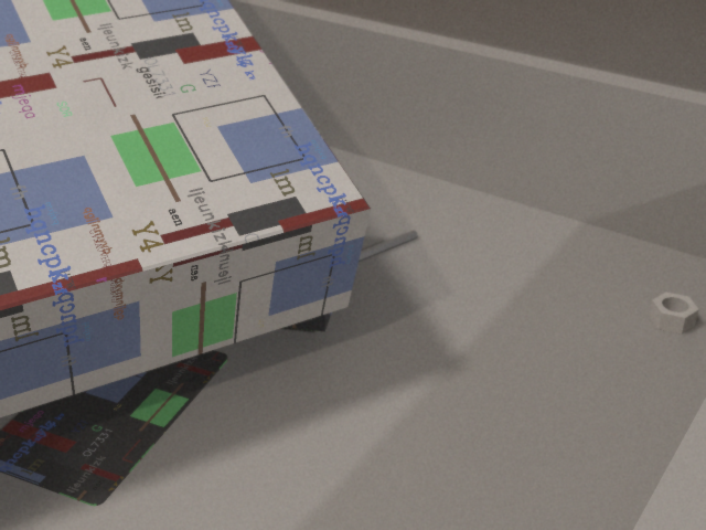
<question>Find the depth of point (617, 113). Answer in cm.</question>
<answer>42.4 cm</answer>
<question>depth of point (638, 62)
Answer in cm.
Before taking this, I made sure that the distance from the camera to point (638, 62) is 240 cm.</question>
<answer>240 cm</answer>
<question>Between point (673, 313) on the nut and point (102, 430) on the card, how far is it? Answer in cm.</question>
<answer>22.6 cm</answer>
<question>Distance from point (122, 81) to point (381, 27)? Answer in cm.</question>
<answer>18.3 cm</answer>
